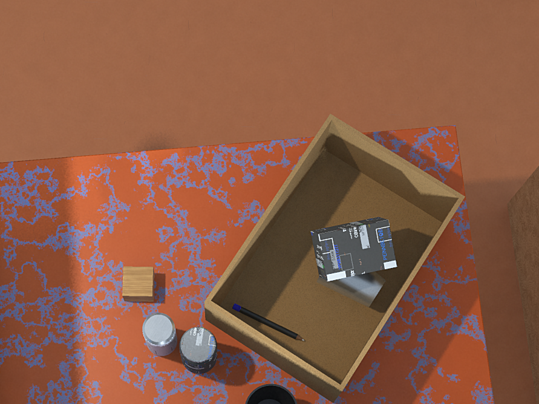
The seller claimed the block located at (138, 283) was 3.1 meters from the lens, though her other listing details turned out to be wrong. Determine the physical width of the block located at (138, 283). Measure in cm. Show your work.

Depth ~ 223.3 cm
Opposite edges: (123, 284), (153, 284)
Apparent size = 153 - 123 = 30 px
Focal length ~ 1310 px
Actual size = depth * apparent size / focal length = 223.3 * 30 / 1310 = 5.1 cm
